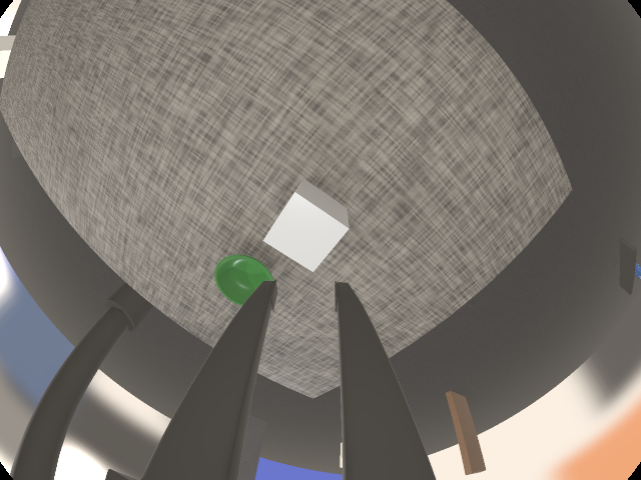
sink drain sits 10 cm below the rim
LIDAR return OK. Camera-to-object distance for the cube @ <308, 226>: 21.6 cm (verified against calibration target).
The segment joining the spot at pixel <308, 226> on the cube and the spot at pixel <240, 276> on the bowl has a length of 15 cm.
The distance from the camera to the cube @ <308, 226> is 21.6 cm.
